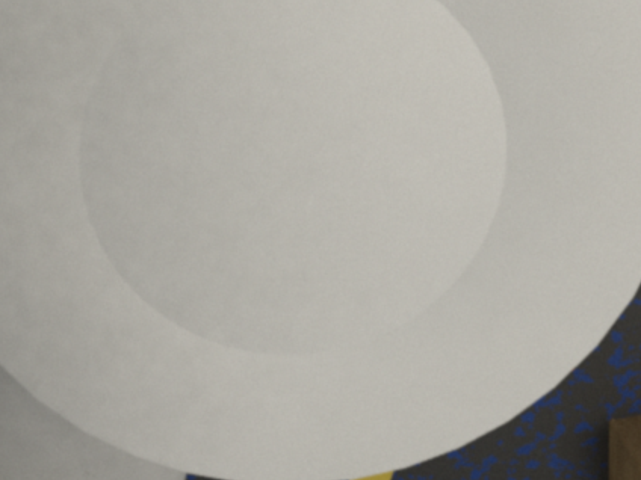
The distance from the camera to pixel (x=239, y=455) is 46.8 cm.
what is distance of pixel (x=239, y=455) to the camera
46.8 cm
